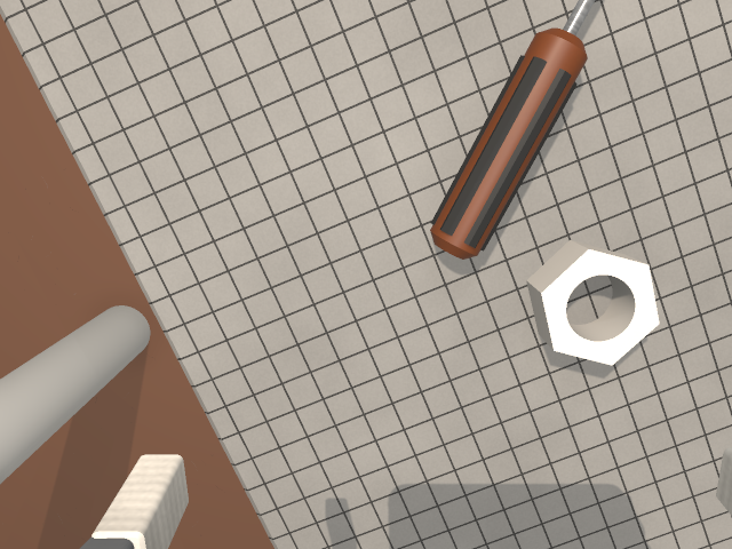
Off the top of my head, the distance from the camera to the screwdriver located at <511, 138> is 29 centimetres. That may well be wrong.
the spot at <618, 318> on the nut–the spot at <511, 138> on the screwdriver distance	7 centimetres
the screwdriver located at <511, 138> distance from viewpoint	17 centimetres
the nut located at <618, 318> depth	19 centimetres
